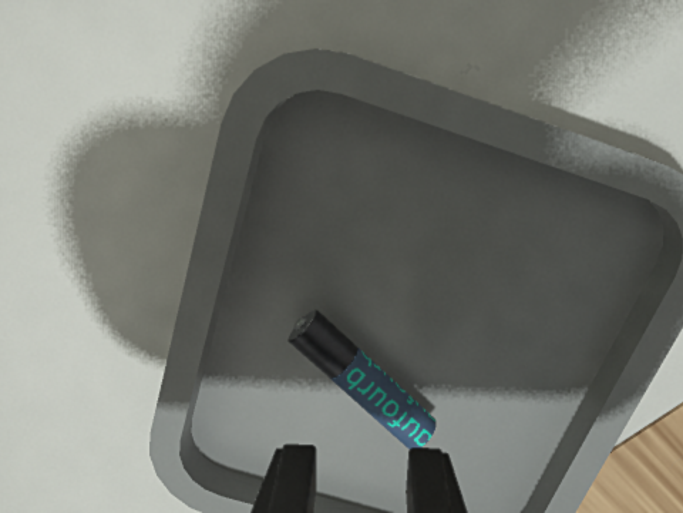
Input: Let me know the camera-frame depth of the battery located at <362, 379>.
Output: 5.4 inches
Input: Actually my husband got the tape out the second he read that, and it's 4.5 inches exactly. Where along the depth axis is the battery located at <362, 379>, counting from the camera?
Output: 4.5 inches
